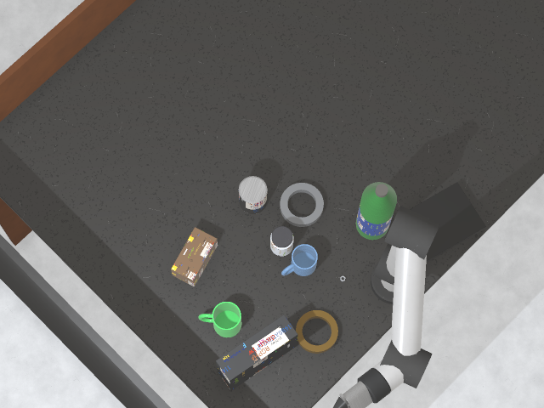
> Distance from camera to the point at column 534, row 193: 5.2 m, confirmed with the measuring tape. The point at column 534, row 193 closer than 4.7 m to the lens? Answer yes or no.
no
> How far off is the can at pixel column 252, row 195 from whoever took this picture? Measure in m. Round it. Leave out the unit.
4
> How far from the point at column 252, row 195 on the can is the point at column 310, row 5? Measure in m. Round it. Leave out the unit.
0.7
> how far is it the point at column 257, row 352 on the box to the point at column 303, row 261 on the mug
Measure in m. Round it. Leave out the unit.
0.4
